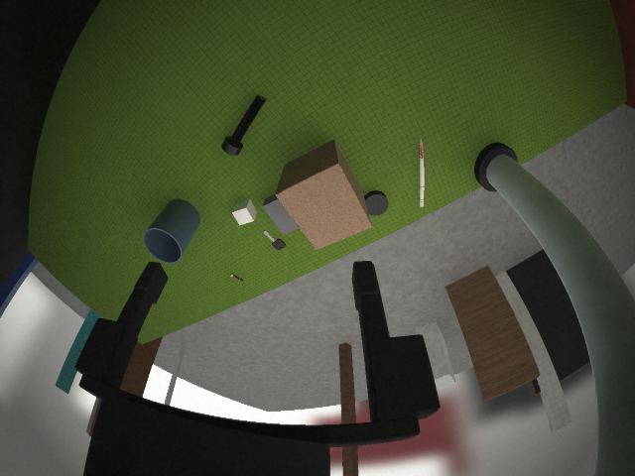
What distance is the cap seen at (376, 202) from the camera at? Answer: About 15.8 inches from the camera.
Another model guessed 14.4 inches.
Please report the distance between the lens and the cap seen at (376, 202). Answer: Estimated at 15.8 inches.
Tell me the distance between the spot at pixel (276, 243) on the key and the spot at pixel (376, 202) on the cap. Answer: About 7.9 inches.
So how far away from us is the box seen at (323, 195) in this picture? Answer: Close to 11.8 inches.
